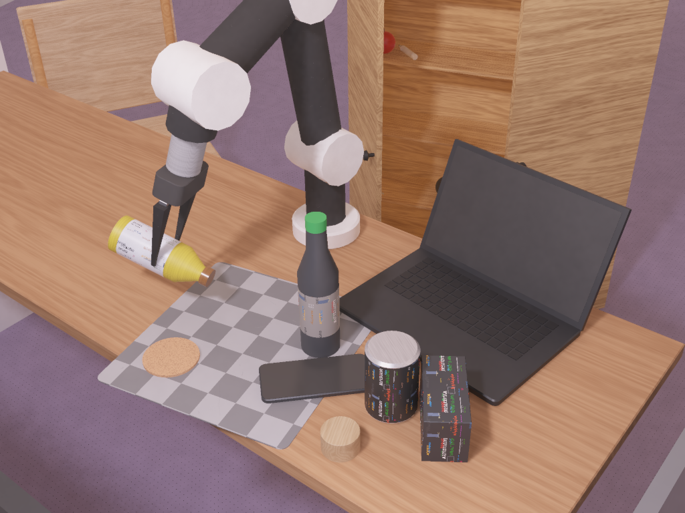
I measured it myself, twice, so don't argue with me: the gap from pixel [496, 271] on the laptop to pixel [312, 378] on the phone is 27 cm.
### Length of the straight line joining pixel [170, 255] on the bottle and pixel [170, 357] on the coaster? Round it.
11 cm

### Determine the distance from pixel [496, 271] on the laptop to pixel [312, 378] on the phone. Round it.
27 cm

